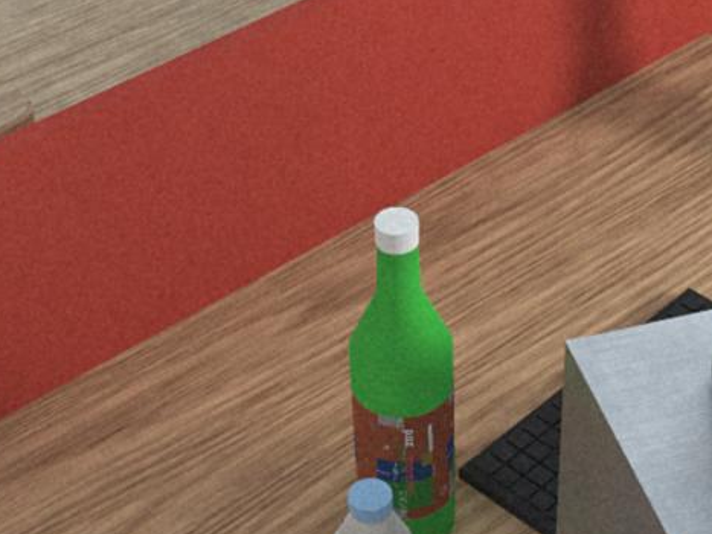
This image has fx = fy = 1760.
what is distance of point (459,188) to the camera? 1.71 m
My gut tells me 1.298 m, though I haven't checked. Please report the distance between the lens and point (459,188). 1.71 m
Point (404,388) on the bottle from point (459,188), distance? 0.495 m
